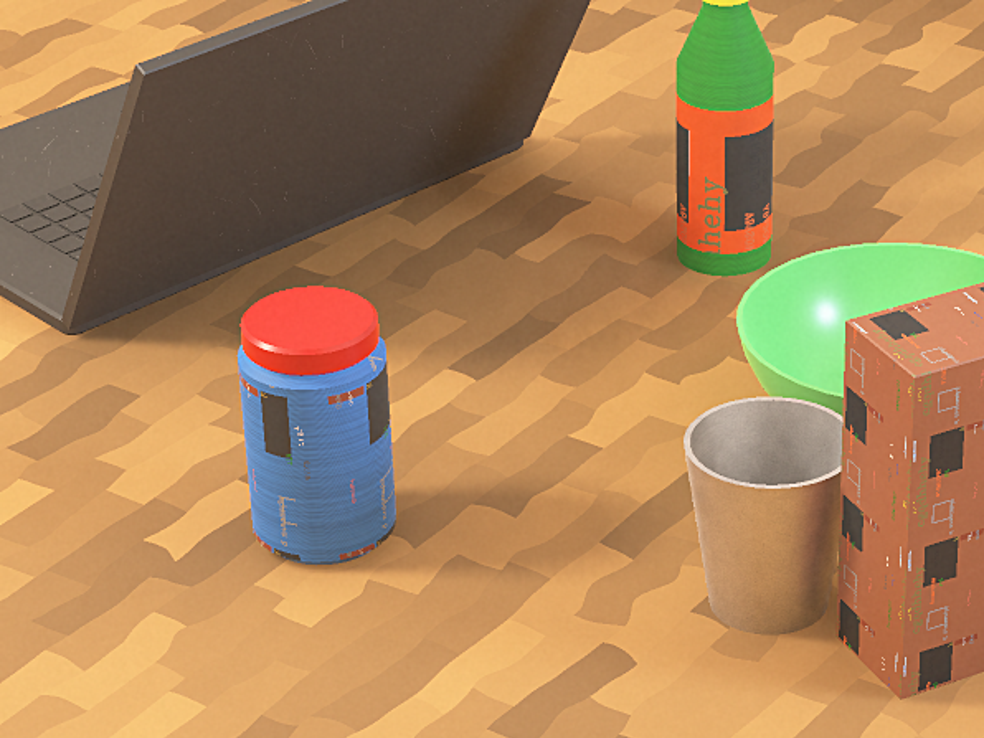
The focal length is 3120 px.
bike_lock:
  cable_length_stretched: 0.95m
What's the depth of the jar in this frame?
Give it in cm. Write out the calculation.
Actual size ≈ 14.1 cm
Opposite edges: (307, 287), (325, 564)
Size in the image = √((325 − 307)² + (564 − 287)²) = 278 px
Distance = focal length × actual size / size in the image = 3120 × 14.1 / 278 = 158.2 cm
